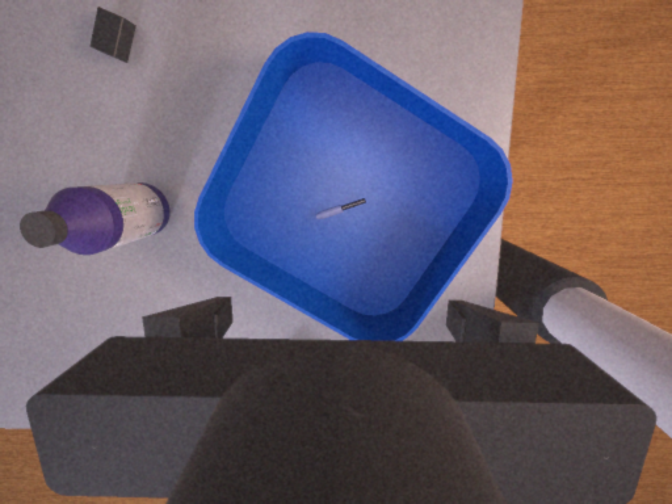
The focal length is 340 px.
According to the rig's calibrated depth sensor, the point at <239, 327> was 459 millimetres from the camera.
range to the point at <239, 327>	459 millimetres.
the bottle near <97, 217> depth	314 millimetres.
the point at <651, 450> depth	1479 millimetres.
